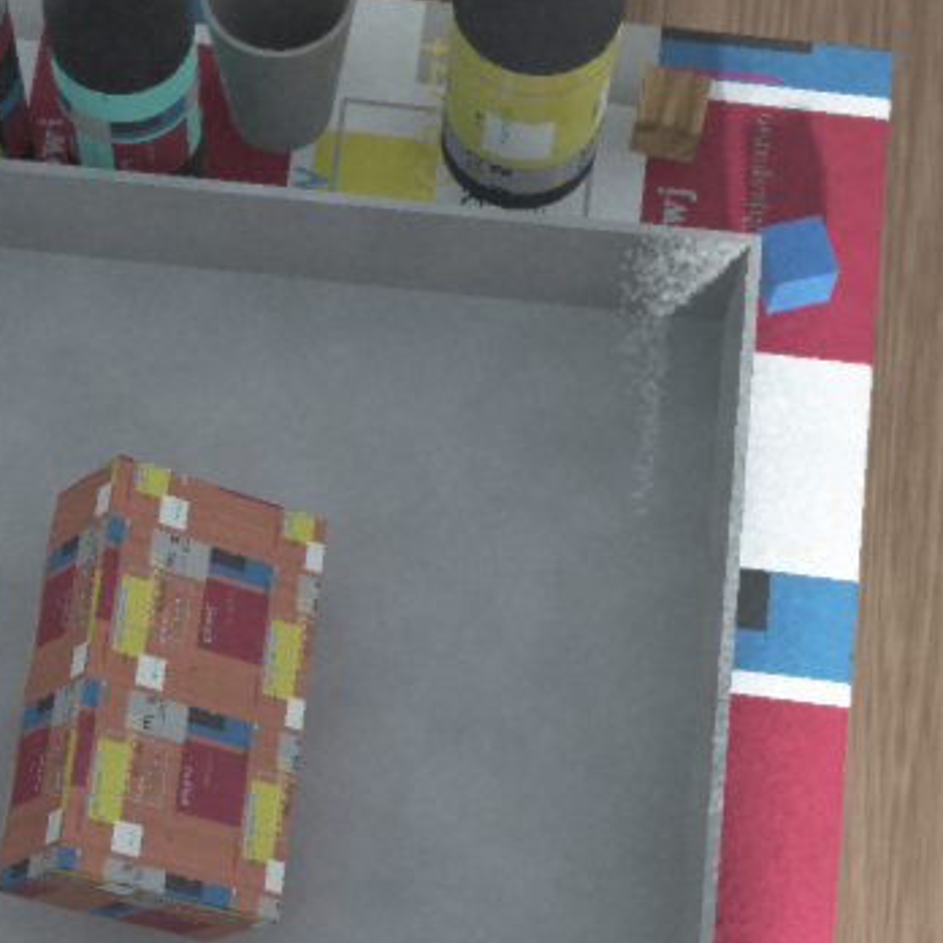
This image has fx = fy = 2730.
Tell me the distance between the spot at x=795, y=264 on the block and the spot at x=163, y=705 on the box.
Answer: roughly 344 mm
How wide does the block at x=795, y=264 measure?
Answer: Around 31 mm across.
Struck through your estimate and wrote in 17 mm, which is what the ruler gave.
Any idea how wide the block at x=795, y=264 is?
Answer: 17 mm wide.
